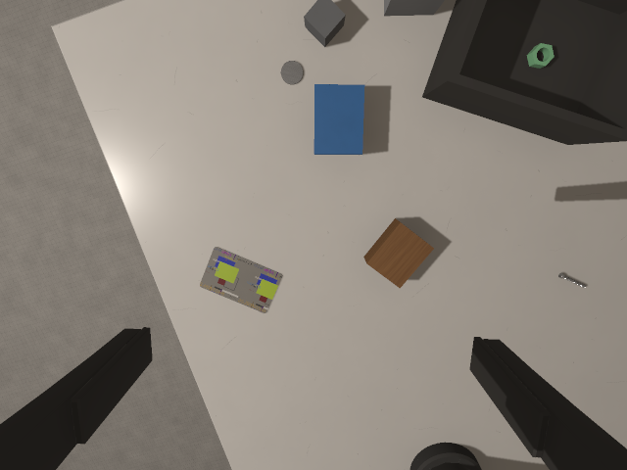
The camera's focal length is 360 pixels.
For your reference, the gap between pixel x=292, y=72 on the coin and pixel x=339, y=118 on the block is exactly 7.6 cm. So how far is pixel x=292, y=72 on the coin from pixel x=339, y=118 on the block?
7.6 cm
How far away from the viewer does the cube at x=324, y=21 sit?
about 34.2 cm
